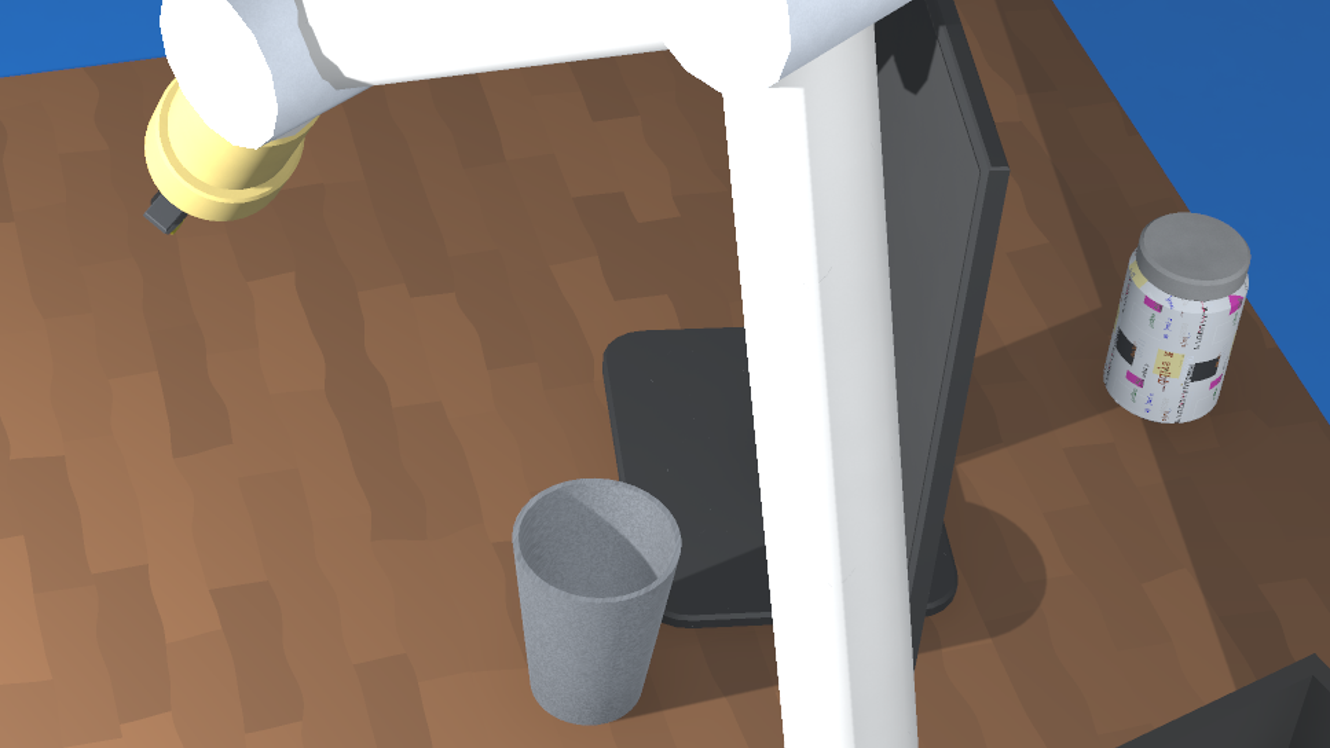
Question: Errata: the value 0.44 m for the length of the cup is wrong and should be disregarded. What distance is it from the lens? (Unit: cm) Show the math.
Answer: True span ≈ 12.2 cm
Opposite edges: (589, 479), (618, 718)
Span in the image = √((618 − 589)² + (718 − 479)²) = 241 px
Focal length ≈ 2860 px
Distance = focal length × true span / span in the image = 2860 × 12.2 / 241 = 144.8 cm
